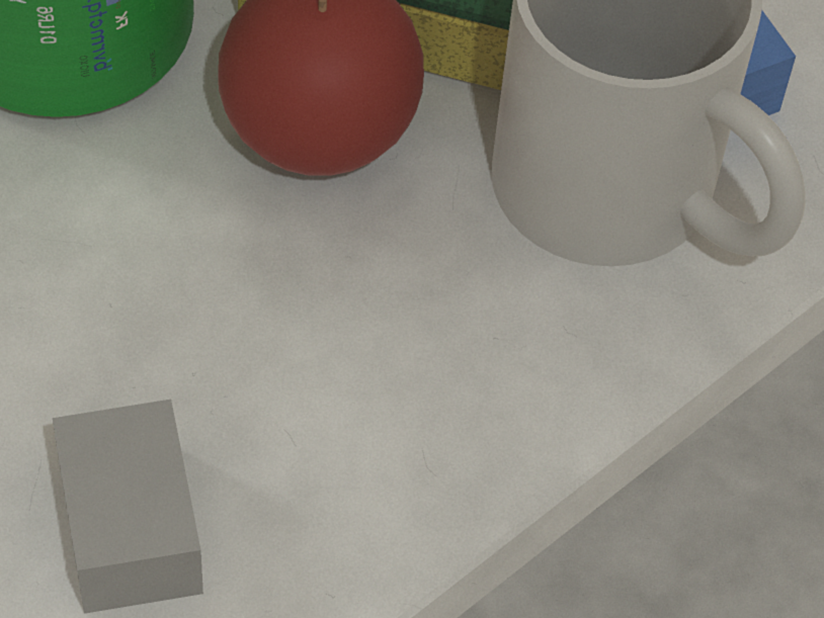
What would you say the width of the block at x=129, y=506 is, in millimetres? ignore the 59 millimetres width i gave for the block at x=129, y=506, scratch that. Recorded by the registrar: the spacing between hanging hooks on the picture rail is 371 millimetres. Just about 35 millimetres.
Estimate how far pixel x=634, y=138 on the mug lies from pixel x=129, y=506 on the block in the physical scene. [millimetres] The distance is about 180 millimetres.
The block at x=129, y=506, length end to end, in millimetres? Estimated 57 millimetres.
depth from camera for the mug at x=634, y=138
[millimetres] 685 millimetres or so.
